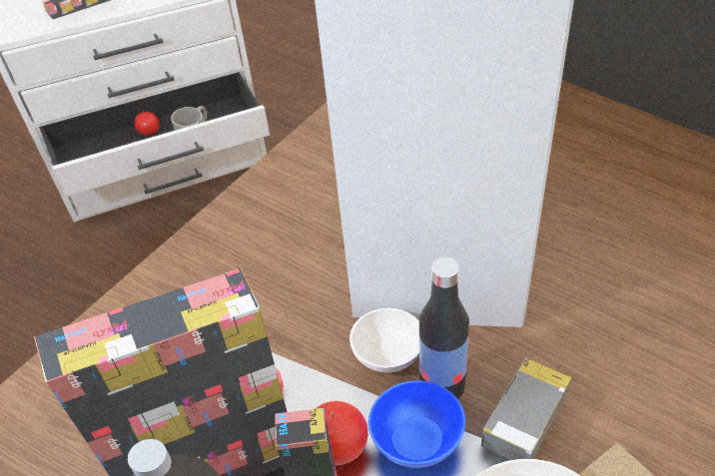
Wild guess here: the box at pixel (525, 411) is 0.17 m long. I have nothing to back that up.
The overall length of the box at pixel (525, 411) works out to 0.129 m.
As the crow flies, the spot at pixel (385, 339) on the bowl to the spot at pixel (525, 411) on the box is 0.231 m.
